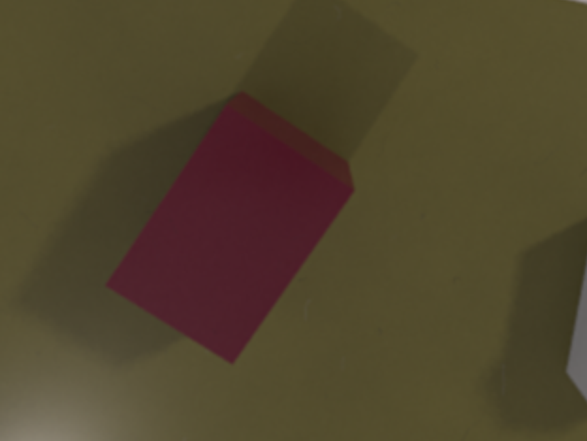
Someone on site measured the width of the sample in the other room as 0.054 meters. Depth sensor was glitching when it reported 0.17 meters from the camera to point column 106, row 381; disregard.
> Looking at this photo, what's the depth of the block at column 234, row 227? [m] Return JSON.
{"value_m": 0.229}
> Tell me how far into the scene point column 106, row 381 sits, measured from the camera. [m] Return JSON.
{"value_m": 0.296}
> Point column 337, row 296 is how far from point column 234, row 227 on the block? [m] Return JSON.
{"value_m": 0.071}
